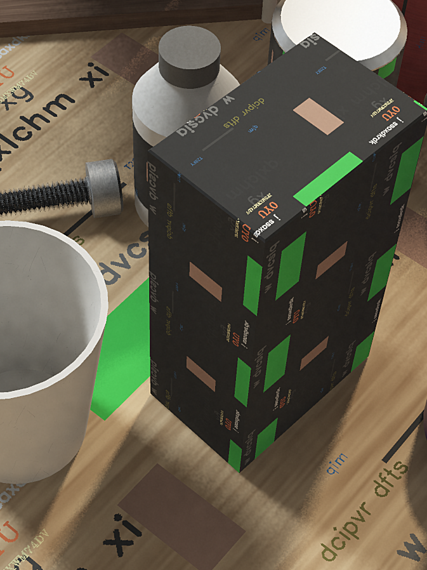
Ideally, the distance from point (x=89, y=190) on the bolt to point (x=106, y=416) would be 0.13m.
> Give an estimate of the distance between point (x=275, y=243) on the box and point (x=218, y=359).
Between point (x=275, y=243) on the box and point (x=218, y=359), the distance is 0.095m.
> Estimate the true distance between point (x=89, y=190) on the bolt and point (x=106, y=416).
Going straight from point (x=89, y=190) on the bolt to point (x=106, y=416) covers 0.129m.
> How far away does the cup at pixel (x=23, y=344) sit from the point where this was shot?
Along the camera's viewing axis, the cup at pixel (x=23, y=344) is 0.607m out.
